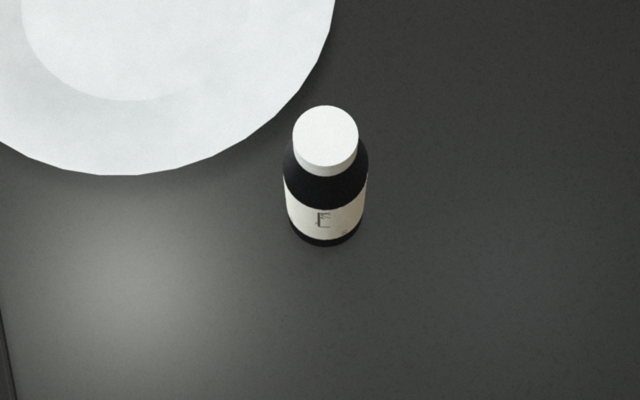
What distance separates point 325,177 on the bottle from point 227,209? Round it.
11 centimeters
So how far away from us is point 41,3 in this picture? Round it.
58 centimeters
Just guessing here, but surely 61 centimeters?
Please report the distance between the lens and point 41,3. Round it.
58 centimeters
